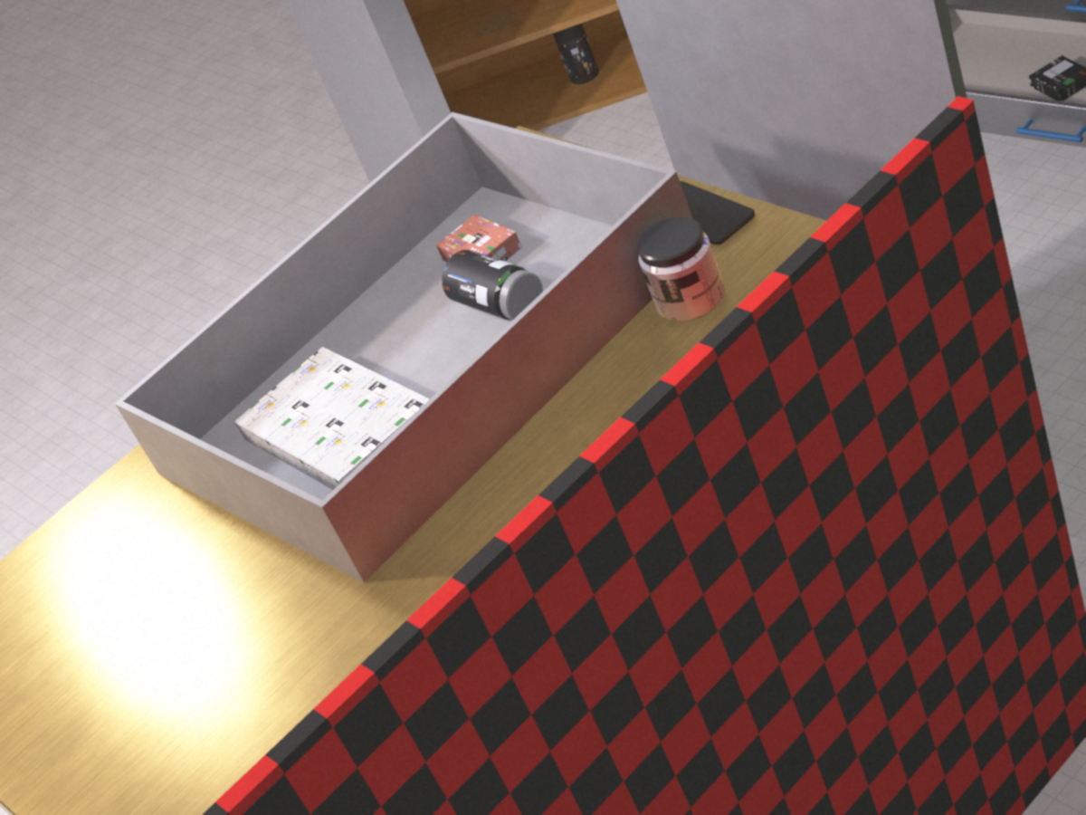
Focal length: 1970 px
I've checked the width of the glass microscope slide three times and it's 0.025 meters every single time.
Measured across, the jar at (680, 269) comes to 0.08 meters.
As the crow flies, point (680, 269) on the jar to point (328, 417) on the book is 0.45 meters.
